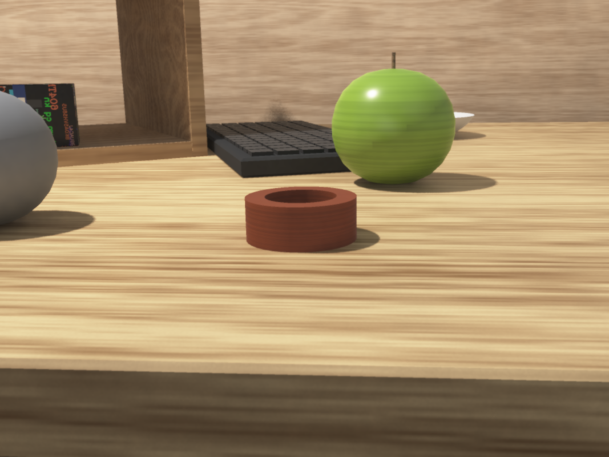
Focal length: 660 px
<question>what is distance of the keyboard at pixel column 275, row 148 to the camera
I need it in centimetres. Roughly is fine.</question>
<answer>around 49 cm</answer>
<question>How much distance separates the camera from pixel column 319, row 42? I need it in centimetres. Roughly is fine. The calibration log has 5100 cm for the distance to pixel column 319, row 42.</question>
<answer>About 103 cm, going by the photo. Is 5100 cm a typo?</answer>
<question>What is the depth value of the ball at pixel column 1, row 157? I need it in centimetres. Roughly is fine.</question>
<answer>around 30 cm</answer>
